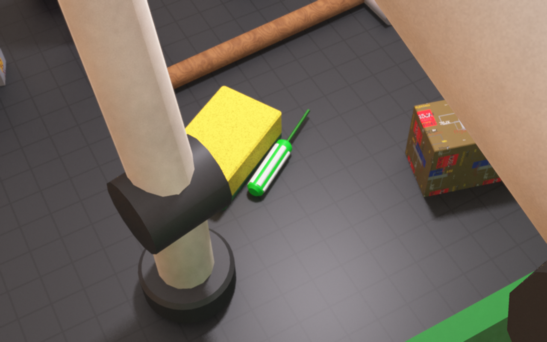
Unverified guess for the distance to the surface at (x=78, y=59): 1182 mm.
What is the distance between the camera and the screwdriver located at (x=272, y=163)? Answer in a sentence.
The camera is separated from the screwdriver located at (x=272, y=163) by 784 mm.

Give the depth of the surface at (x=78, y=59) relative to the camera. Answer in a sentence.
The surface at (x=78, y=59) is at a depth of 903 mm.

